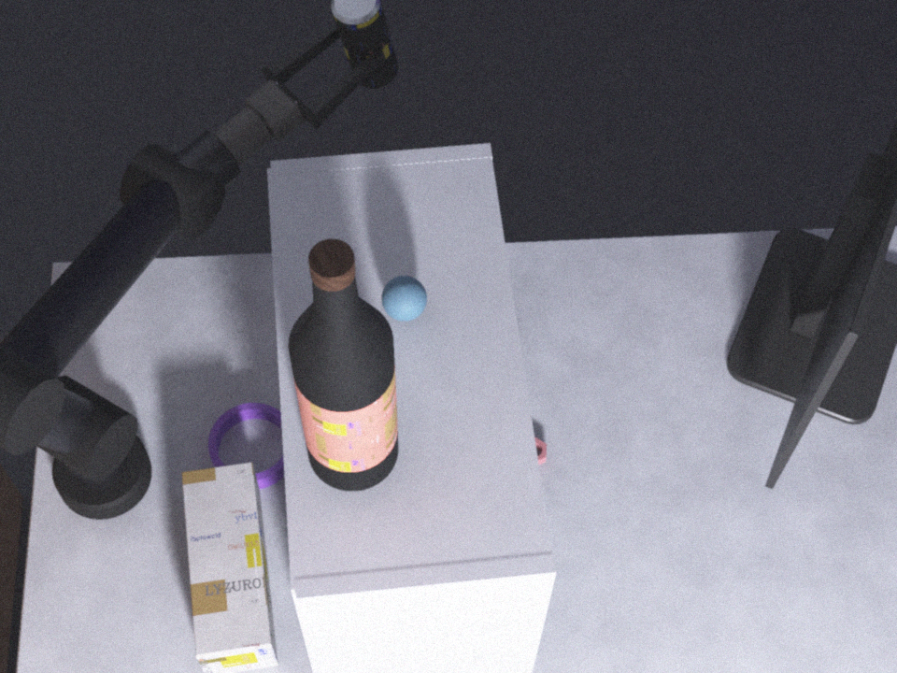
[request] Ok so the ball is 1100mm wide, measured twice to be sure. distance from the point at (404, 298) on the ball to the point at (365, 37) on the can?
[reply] approximately 420mm
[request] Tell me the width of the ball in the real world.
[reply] I think there's been a mix-up: it looks like 39mm, not 1100mm.
